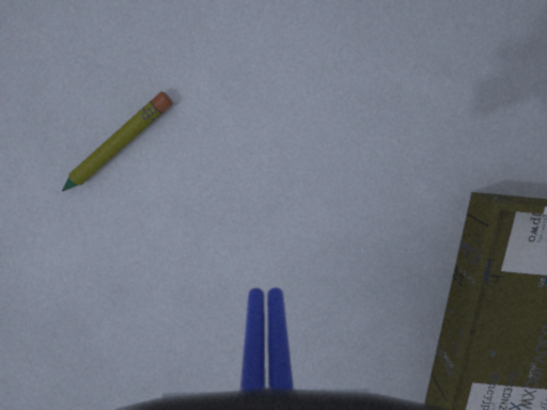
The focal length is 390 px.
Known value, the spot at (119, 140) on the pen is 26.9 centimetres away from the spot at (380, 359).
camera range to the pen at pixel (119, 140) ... 27.1 centimetres
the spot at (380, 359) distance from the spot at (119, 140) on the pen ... 26.9 centimetres
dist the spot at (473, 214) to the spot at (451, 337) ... 9.7 centimetres
